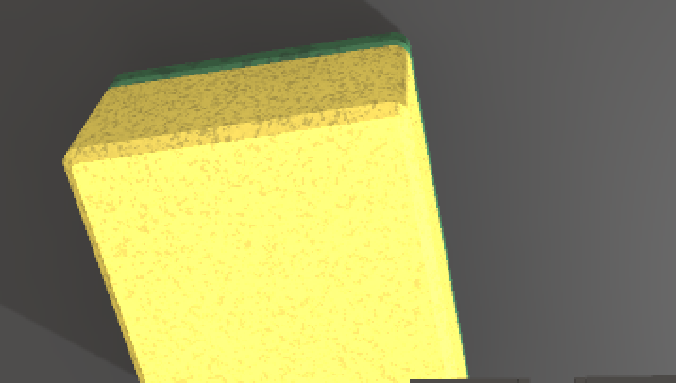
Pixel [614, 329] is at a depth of 237 millimetres.
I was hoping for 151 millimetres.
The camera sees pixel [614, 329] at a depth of 237 millimetres.
